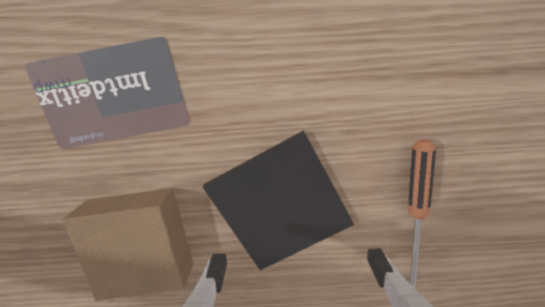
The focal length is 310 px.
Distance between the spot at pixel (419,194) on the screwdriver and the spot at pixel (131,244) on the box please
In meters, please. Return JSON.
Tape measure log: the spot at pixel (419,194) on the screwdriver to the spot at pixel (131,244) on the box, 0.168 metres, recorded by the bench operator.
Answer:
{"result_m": 0.168}
